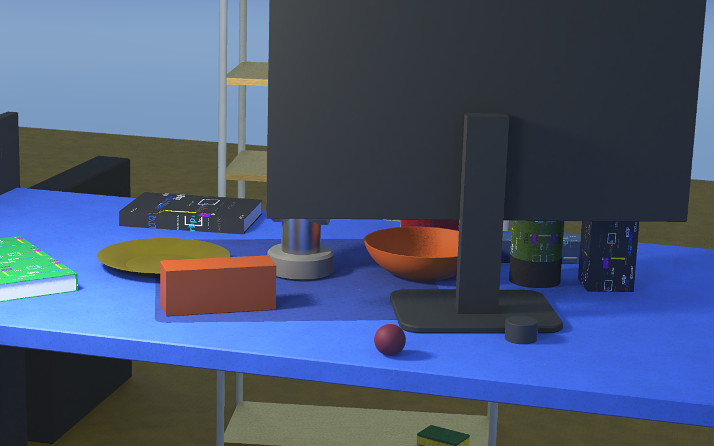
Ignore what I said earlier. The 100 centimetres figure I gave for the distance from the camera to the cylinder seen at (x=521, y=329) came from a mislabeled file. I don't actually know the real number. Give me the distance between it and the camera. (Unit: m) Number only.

1.86

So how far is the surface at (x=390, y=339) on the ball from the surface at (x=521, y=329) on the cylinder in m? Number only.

0.19

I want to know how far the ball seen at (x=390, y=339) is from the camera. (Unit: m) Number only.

1.79

